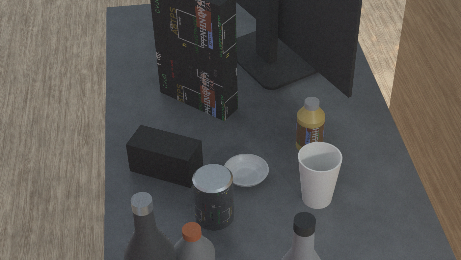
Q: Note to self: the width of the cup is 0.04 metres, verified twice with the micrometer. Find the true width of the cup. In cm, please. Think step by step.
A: Physical span = 4.0 cm (your figure)
Answer: 4.0 cm
